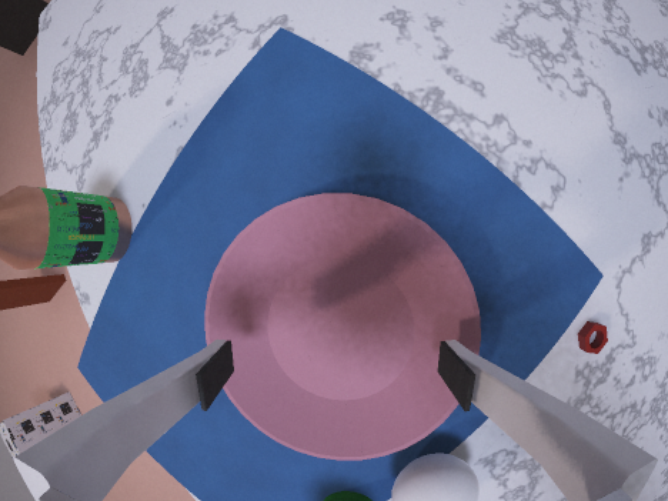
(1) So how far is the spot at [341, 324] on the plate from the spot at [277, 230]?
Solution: ~67 millimeters
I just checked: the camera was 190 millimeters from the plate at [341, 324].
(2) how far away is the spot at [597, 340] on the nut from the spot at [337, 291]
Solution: I get 183 millimeters.
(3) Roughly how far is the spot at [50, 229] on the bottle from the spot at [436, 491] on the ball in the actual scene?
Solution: I get 277 millimeters.
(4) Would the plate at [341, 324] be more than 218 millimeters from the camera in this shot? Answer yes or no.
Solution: no
